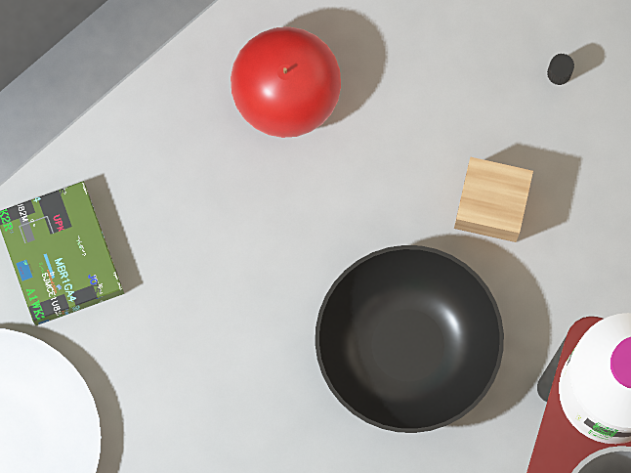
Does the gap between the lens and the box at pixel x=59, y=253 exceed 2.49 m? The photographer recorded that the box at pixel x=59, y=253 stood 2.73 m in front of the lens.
Yes.

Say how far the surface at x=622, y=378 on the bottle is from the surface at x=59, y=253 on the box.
0.65 m.

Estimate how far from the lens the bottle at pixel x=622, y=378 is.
2.24 m.

